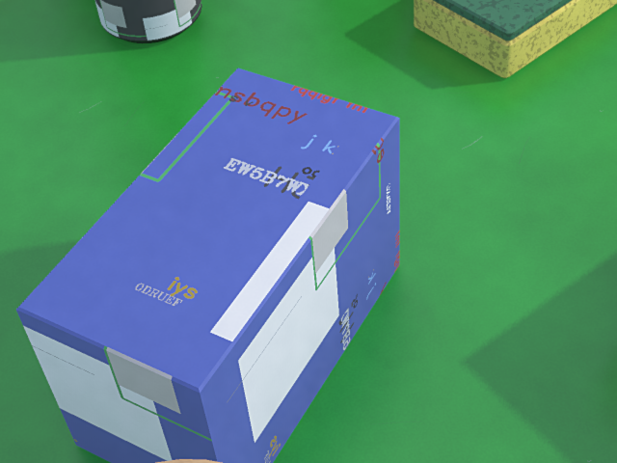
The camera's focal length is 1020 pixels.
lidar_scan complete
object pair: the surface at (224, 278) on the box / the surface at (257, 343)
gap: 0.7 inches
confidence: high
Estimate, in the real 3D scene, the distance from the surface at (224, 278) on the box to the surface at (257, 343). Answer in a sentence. The vector from the surface at (224, 278) on the box to the surface at (257, 343) has a length of 0.7 inches.
